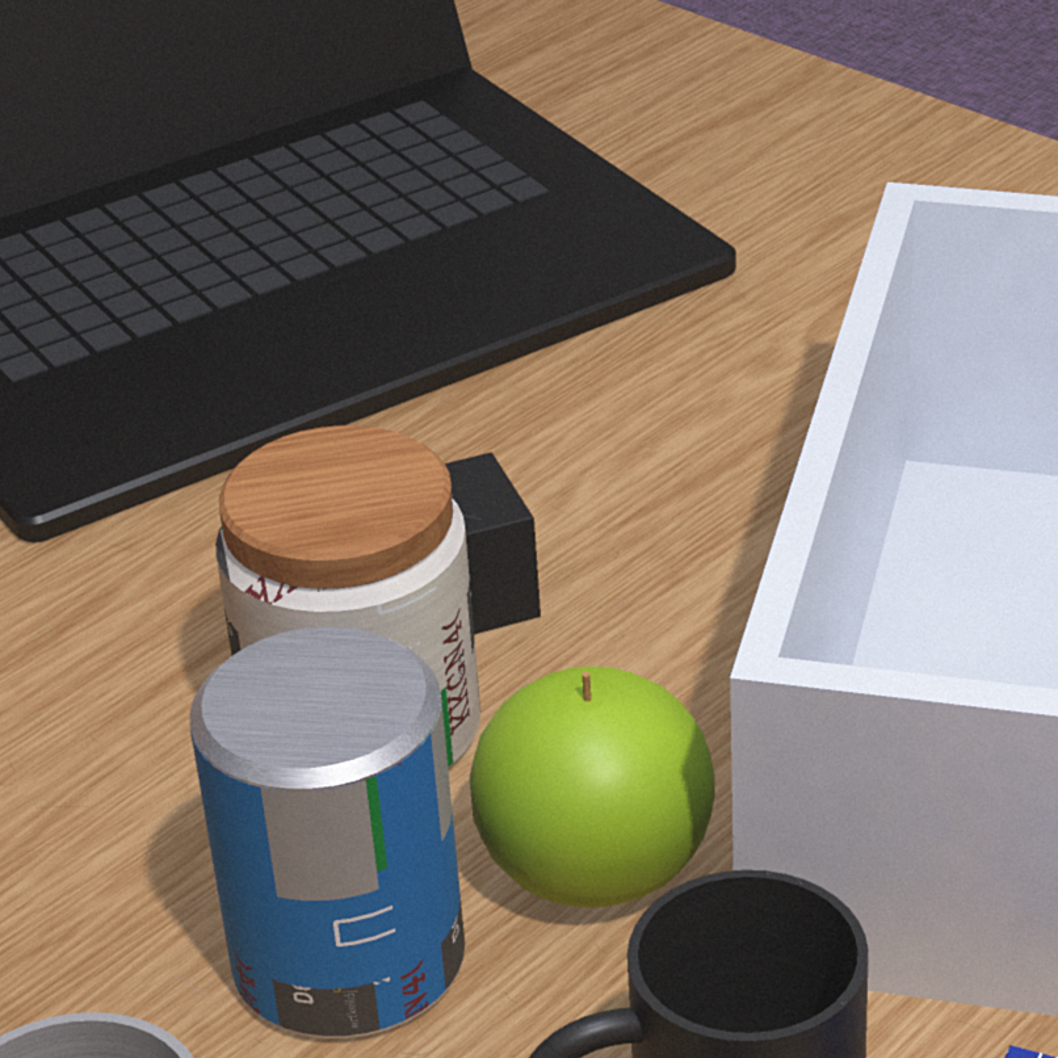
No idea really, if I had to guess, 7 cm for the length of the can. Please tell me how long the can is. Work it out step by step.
Distance from the camera ≈ 84.2 cm
Edge pixels: (305, 629), (355, 1036)
Size in pixels = √((355 - 305)² + (1036 - 629)²) = 410 px
Focal length ≈ 2760 px
Actual size = distance from the camera · size in pixels / focal length = 84.2 · 410 / 2760 = 12.5 cm
